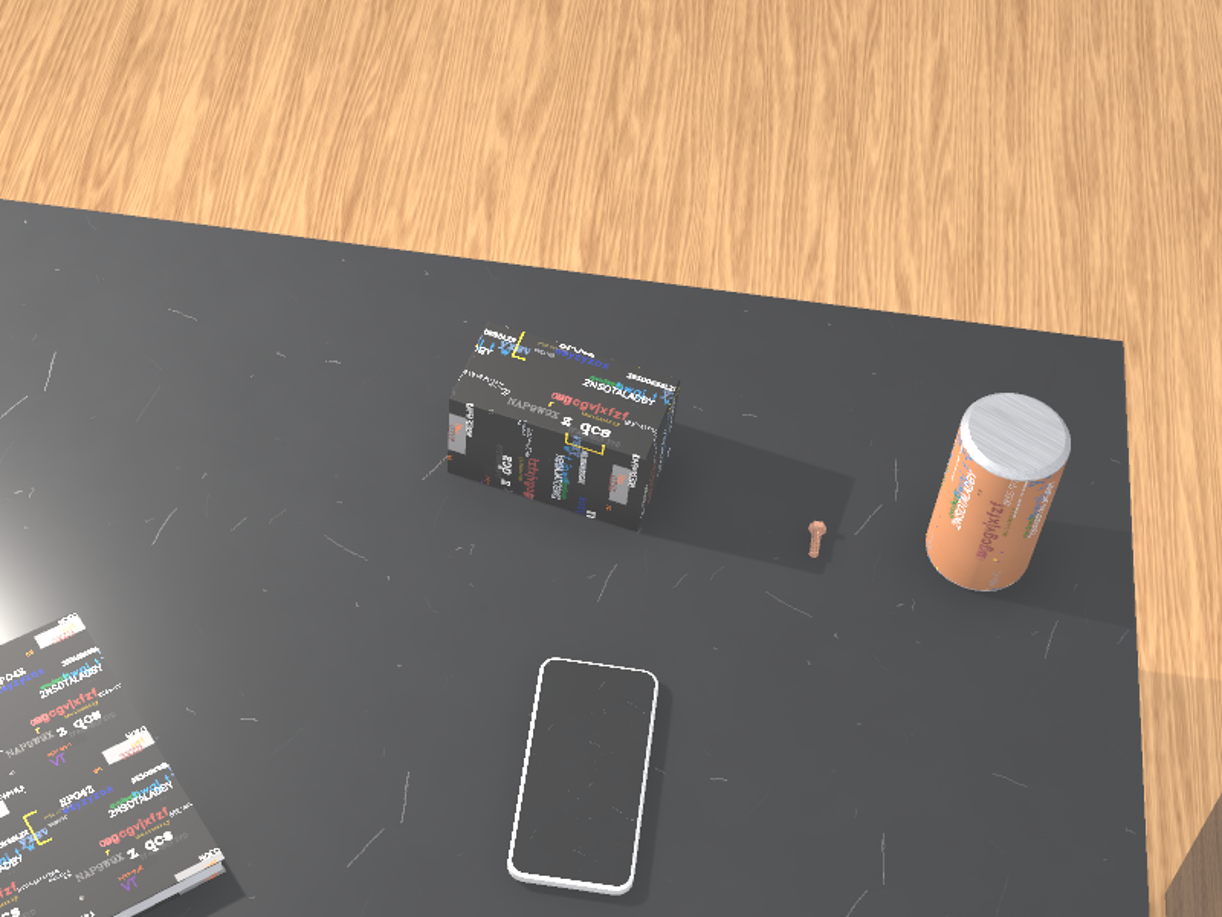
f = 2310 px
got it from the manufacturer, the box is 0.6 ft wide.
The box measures 0.6 ft across.
